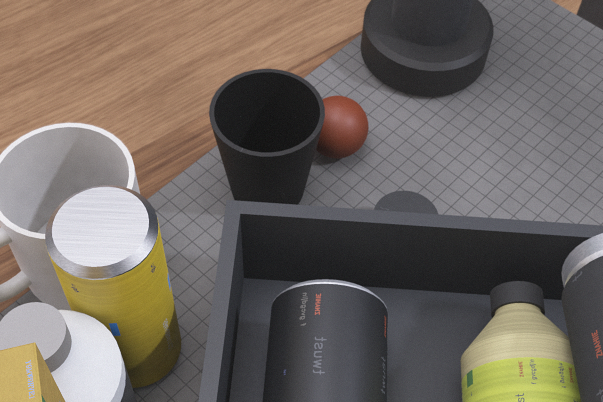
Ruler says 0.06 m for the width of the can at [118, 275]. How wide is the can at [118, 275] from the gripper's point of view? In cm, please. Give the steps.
True span ≈ 6.0 cm, as given
No estimate is needed, so the answer is 6.0 cm.
